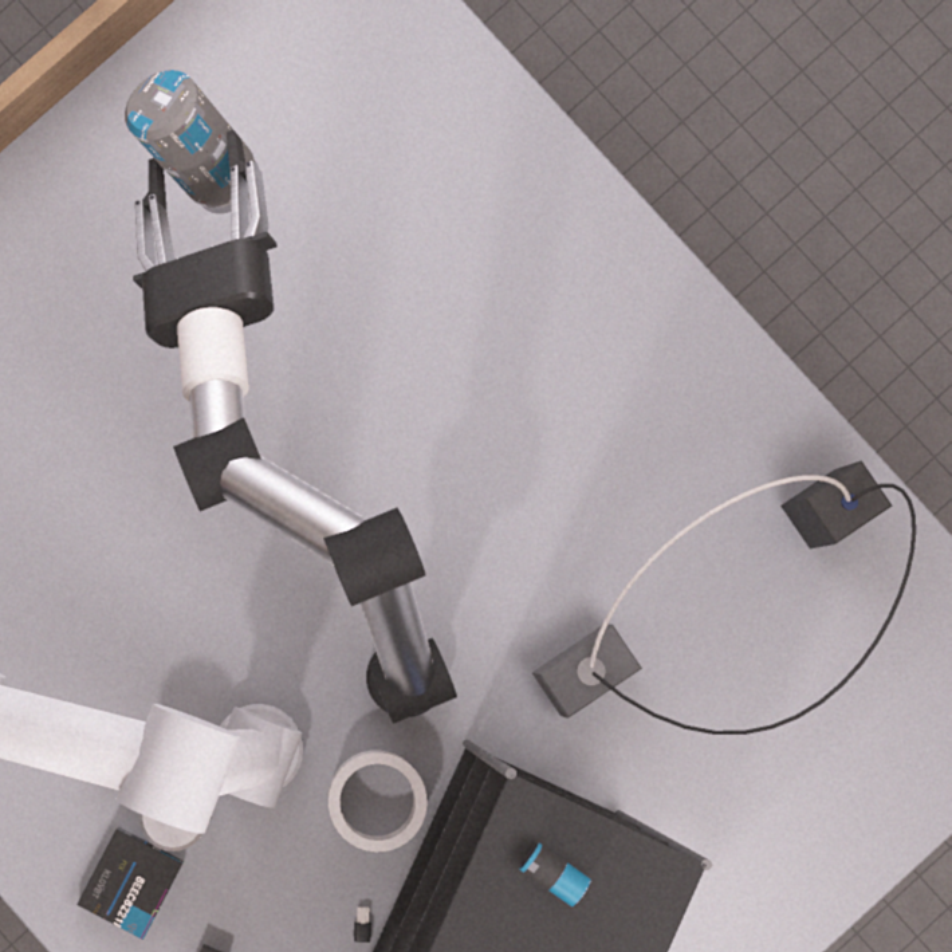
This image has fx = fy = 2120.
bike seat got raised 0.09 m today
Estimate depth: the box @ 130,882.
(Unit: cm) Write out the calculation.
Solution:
True size ≈ 7.5 cm
Edges: (96, 865), (163, 900)
Size in pixels = √((163 - 96)² + (900 - 865)²) = 76 px
Depth = focal length × true size / size in pixels = 2120 × 7.5 / 76 = 209.2 cm
